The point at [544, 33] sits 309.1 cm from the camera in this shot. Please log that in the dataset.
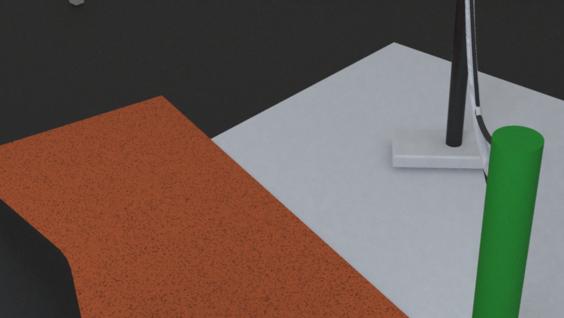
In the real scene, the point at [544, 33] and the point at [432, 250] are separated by 236.8 cm, point to point.
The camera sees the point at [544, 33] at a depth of 309.1 cm.
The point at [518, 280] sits 66.3 cm from the camera.
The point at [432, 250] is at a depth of 92 cm.
